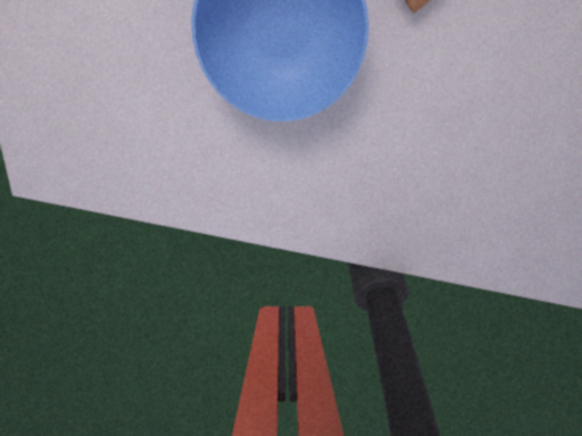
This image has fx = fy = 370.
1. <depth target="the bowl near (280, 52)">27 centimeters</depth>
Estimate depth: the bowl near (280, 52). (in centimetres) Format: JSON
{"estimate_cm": 27}
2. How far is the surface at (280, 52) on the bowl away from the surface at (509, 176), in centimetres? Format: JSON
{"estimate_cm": 24.4}
